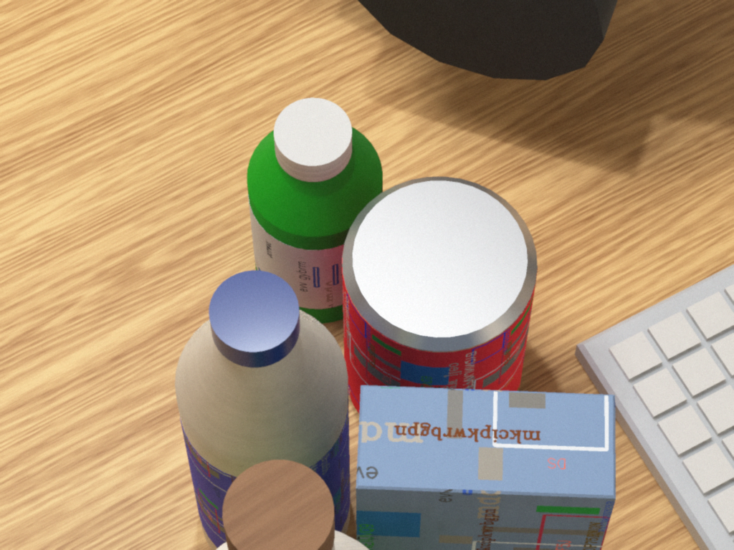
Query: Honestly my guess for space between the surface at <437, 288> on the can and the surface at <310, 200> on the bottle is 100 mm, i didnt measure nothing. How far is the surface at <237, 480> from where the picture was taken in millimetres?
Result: 608 mm
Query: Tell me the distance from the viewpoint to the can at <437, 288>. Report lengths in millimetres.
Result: 845 mm
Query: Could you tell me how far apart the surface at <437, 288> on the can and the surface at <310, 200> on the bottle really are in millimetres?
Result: 68 mm
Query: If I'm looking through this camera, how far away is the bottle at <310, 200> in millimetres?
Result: 877 mm
